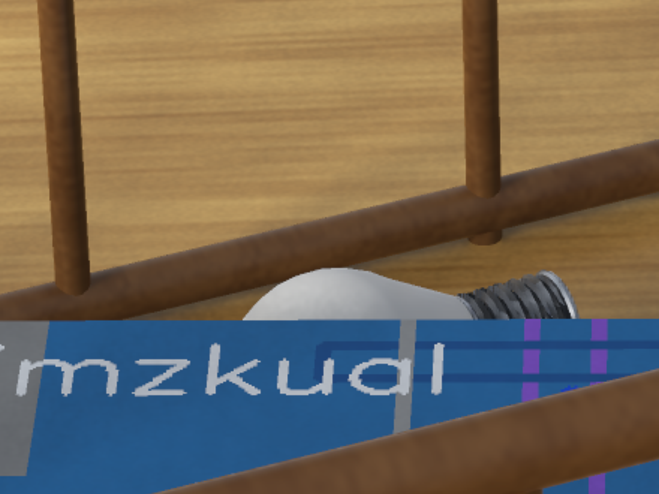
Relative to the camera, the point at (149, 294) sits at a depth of 71.5 cm.
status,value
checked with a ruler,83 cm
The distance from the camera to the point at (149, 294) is 83 cm.
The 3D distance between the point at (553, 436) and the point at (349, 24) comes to 40.7 cm.
